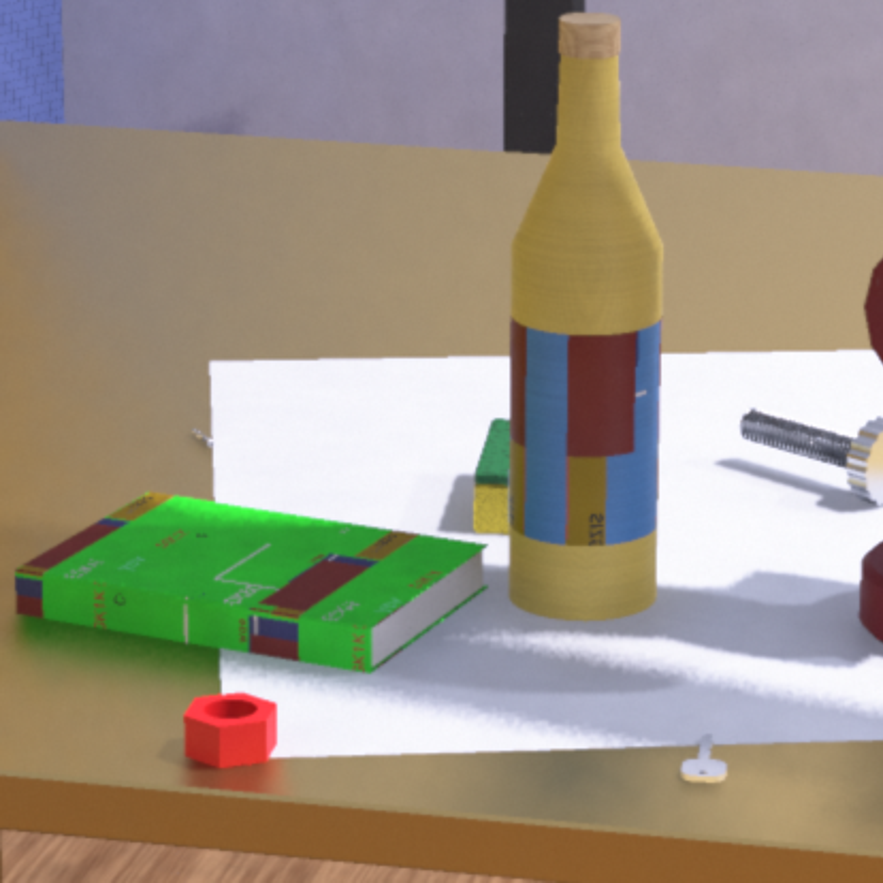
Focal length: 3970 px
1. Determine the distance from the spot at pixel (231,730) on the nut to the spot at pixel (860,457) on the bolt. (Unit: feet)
roughly 1.6 ft
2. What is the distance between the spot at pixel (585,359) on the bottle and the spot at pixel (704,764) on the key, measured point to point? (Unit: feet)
roughly 0.8 ft
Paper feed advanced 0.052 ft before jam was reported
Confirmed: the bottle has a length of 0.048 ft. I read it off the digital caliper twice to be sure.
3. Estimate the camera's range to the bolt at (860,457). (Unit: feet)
roughly 7.1 ft
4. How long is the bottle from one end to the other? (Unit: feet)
It looks closer to 1 ft, so I'd double-check that 0.048 ft.
